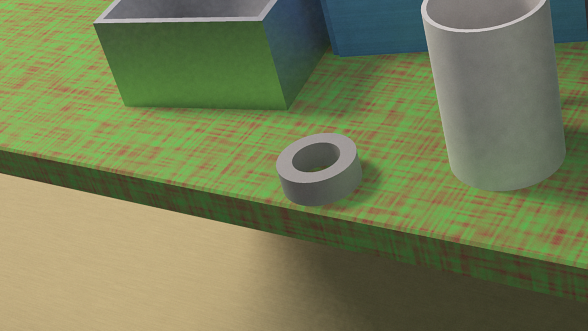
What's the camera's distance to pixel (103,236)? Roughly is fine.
75 inches.
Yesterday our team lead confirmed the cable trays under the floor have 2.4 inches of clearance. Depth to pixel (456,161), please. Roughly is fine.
26 inches.
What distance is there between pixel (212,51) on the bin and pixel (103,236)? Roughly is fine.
47 inches.
